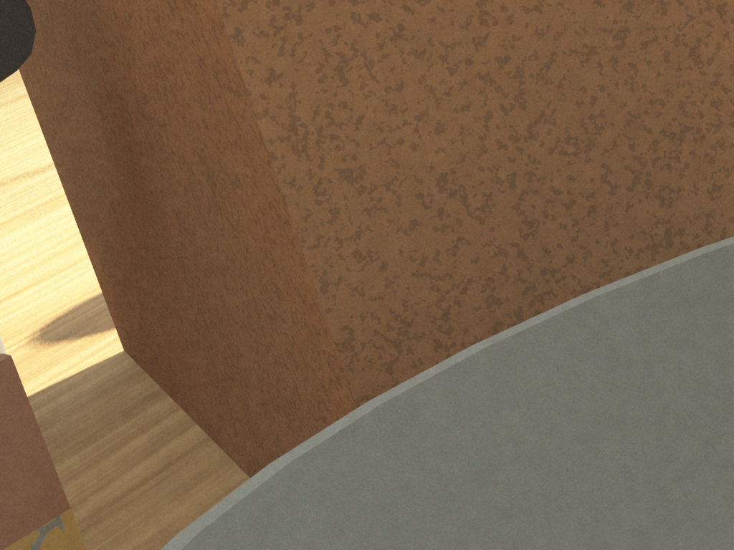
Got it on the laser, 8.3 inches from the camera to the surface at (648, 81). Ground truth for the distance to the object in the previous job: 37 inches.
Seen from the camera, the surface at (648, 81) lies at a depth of 8.3 inches.
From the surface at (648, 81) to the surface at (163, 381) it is 7.1 inches.
